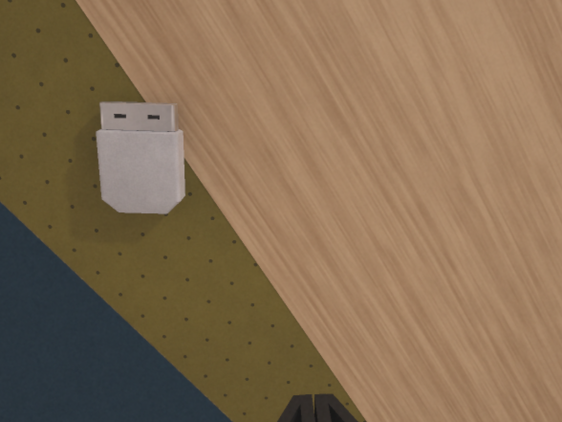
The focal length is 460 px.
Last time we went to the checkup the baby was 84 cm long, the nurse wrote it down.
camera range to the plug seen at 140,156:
18.7 cm
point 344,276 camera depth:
21.5 cm
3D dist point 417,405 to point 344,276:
8.2 cm
